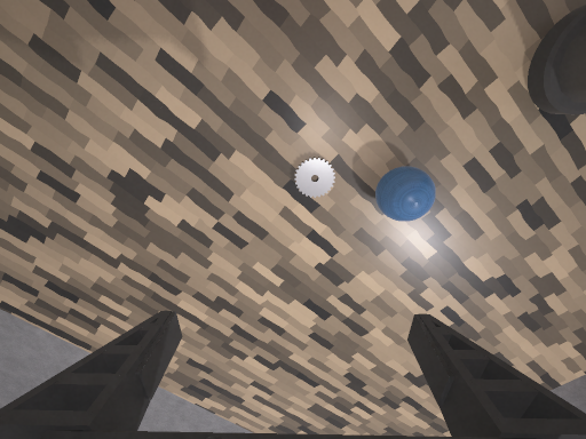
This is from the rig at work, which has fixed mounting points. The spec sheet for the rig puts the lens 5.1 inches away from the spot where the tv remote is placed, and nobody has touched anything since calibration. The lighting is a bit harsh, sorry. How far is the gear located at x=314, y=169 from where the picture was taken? 10.5 inches.
